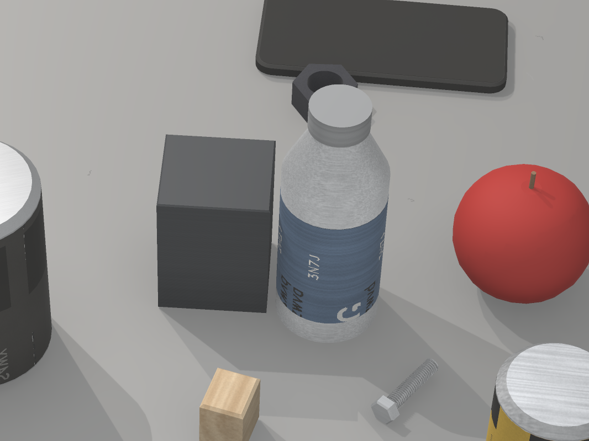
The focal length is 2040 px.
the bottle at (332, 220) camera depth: 97.2 cm
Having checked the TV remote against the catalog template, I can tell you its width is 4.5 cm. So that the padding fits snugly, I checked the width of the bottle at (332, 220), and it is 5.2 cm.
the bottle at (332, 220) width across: 5.2 cm
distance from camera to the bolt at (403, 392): 100 cm
